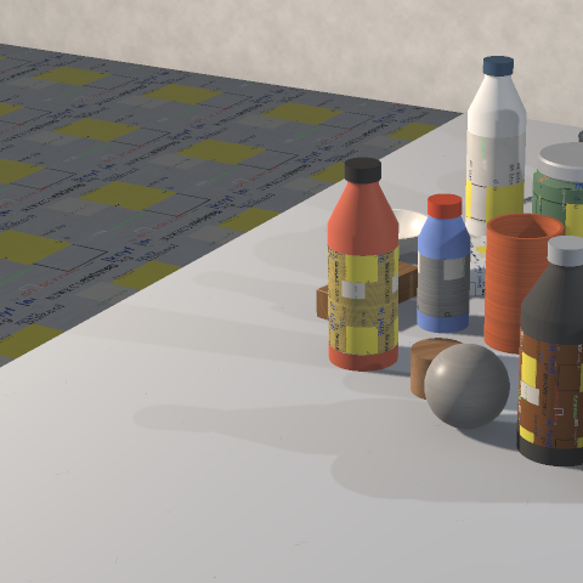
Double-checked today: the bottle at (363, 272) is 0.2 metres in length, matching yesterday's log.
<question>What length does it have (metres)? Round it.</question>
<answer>0.2 metres</answer>
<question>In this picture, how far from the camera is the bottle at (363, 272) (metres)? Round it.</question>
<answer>roughly 1.6 metres</answer>
